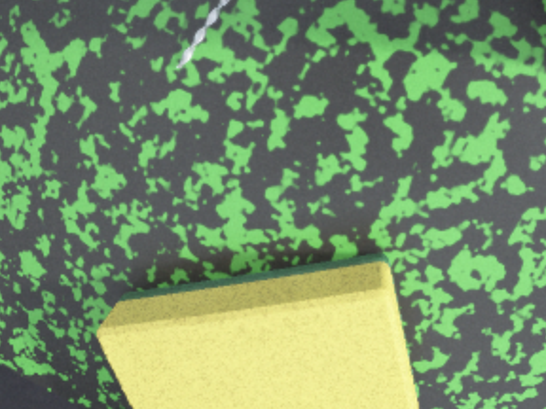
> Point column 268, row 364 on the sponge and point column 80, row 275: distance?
91 millimeters
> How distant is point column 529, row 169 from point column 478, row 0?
62 millimeters
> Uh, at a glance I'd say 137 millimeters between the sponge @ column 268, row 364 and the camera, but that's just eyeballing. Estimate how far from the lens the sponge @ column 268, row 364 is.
193 millimeters
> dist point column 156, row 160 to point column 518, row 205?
132 millimeters
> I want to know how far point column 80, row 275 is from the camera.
229 millimeters
